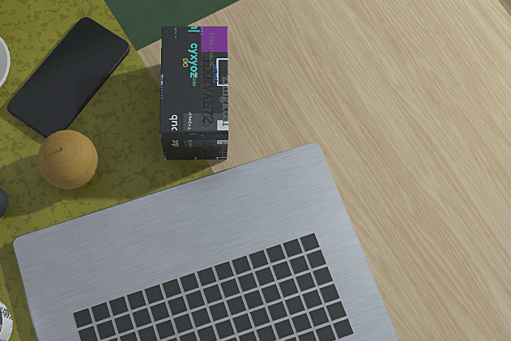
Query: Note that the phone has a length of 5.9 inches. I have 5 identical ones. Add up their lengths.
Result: Going by the figure you gave, it's 29.5 inches.
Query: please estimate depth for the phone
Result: The depth is 29.9 inches.
